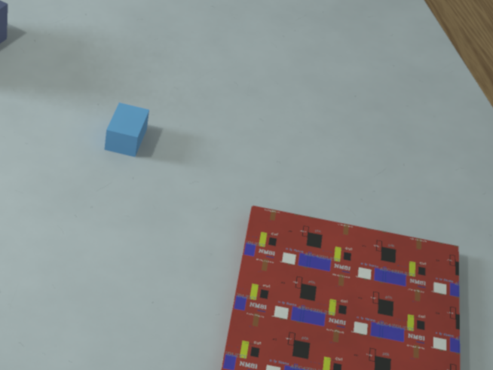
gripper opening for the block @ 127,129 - 3 cm
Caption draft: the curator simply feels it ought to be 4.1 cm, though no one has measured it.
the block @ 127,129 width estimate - 3 cm
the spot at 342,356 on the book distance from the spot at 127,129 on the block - 27.4 cm
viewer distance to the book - 88.3 cm
